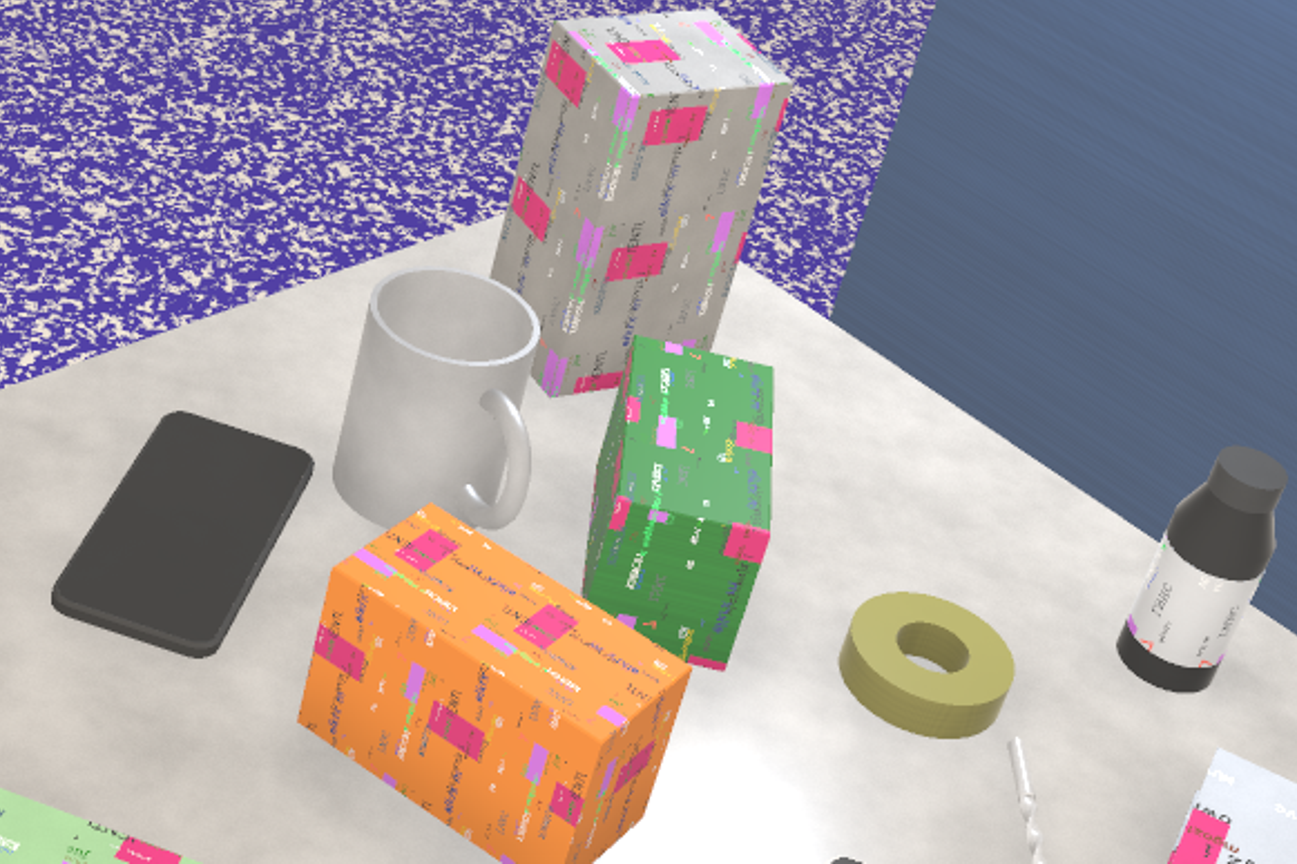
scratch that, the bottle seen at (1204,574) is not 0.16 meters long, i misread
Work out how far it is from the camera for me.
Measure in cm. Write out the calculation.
Real size ≈ 11.4 cm
Endpoints: (1154, 683), (1260, 452)
Apparent size = √((1260 − 1154)² + (683 − 452)²) = 254 px
Focal length ≈ 2640 px
Depth = focal length × real size / apparent size = 2640 × 11.4 / 254 = 118.5 cm
